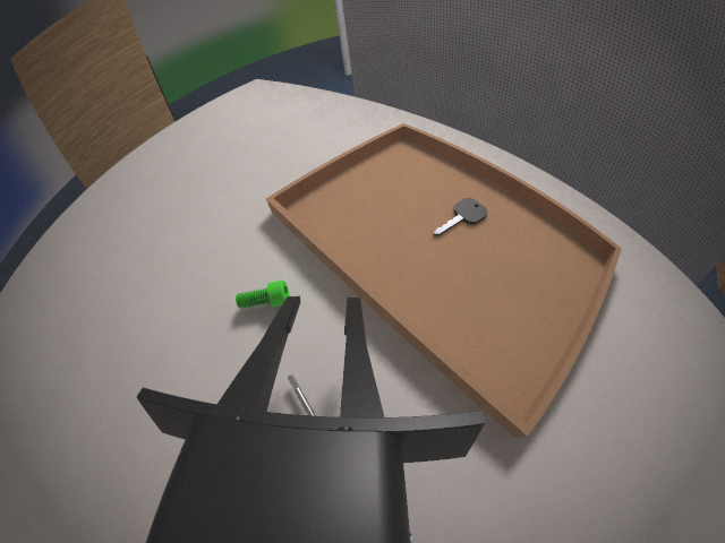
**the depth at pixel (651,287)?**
around 175 millimeters

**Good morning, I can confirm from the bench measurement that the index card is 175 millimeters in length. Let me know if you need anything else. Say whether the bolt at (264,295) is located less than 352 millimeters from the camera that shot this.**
yes

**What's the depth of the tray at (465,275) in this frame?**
around 205 millimeters

